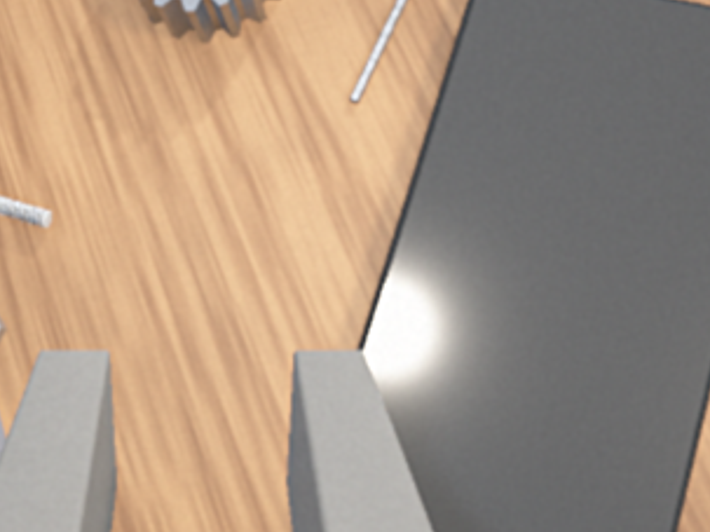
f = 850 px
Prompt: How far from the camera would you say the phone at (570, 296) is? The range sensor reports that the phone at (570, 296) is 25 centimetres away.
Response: 25 centimetres

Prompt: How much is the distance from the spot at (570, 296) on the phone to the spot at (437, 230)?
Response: approximately 4 centimetres

